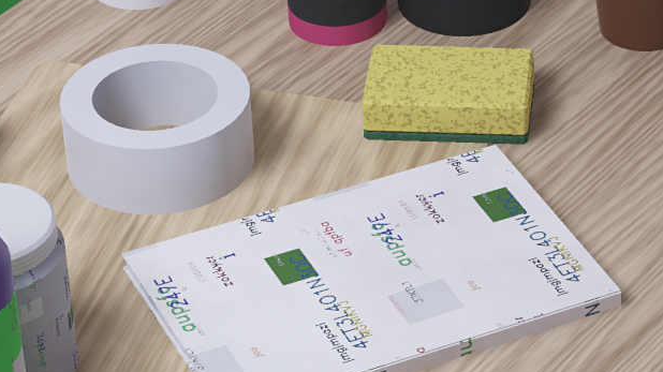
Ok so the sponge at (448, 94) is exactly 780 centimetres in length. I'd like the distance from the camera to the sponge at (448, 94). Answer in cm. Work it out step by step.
780 centimetres can't be right, so I'll go by the picture.
Real size ≈ 10.4 cm
Endpoints: (364, 91), (532, 96)
Size in pixels = √((532 - 364)² + (96 - 91)²) = 168 px
Focal length ≈ 3240 px
Depth = focal length × real size / size in pixels = 3240 × 10.4 / 168 = 200.6 cm
